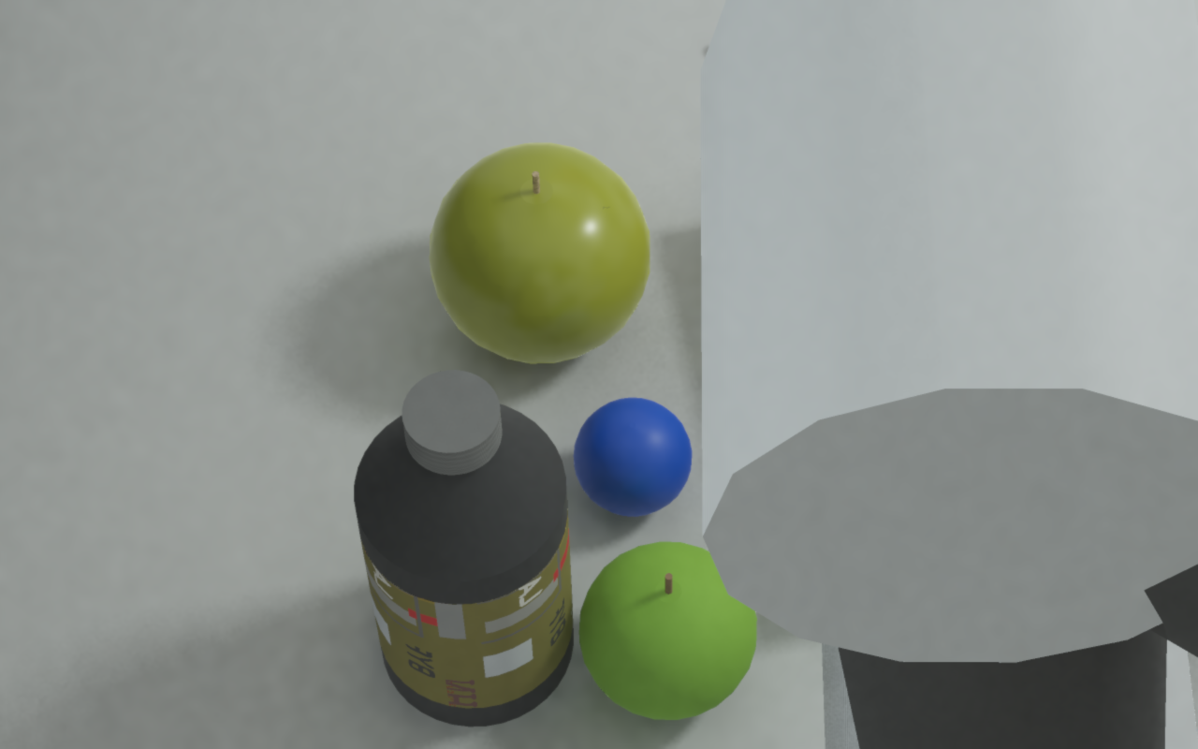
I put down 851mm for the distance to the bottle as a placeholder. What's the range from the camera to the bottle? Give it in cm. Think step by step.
Real span ≈ 6.6 cm
Edge pixels: (363, 555), (568, 541)
Span in pixels = √((568 - 363)² + (555 - 541)²) = 205 px
Focal length ≈ 2570 px
Distance from the camera = focal length × real span / span in pixels = 2570 × 6.6 / 205 = 82.7 cm
